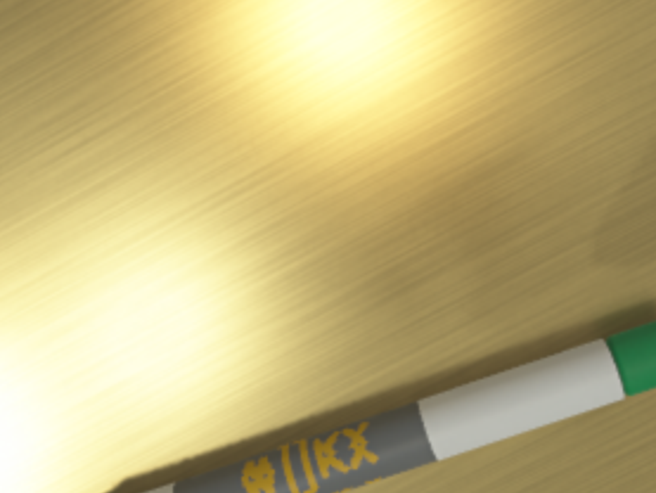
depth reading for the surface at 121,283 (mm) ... 149
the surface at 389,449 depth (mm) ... 146
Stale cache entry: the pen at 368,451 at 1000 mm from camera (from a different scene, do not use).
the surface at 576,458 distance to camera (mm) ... 156
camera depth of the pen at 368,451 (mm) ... 146
